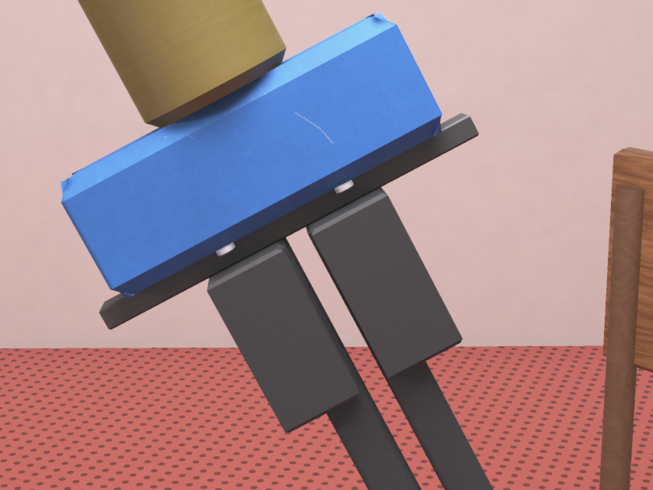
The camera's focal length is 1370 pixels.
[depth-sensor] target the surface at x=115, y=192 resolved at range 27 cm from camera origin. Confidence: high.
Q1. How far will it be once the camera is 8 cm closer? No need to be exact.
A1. 19 cm.

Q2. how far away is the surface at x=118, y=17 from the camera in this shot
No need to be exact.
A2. 26 cm.

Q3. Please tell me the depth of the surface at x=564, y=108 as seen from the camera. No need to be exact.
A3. 227 cm.

